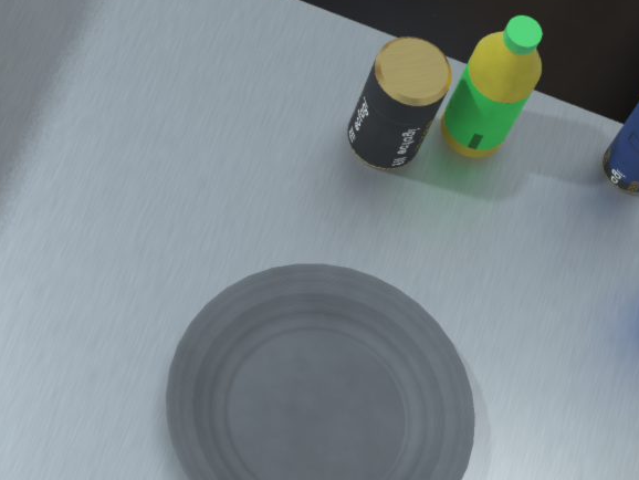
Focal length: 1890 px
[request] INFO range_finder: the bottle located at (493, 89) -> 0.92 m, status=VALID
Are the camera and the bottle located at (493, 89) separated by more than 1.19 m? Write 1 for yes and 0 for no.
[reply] 0
